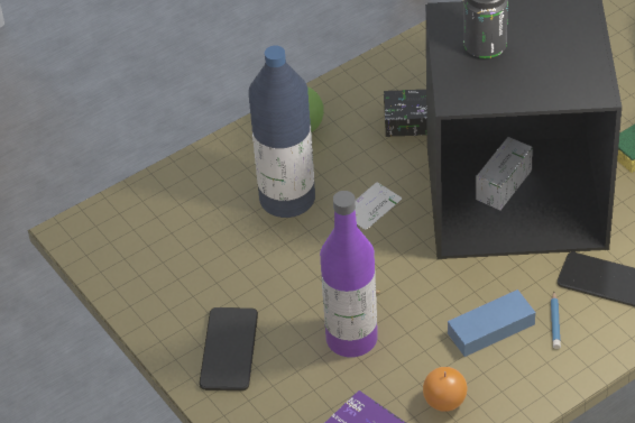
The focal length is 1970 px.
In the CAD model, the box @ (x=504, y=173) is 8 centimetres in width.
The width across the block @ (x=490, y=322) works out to 7 centimetres.
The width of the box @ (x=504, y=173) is 8 centimetres.
